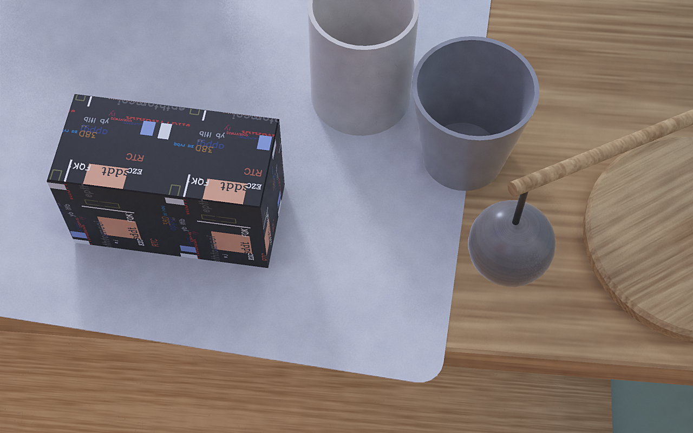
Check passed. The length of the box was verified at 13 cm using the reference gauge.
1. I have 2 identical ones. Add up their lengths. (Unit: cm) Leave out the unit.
26
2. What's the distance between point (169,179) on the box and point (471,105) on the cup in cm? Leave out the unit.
20
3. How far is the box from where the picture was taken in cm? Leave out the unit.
57
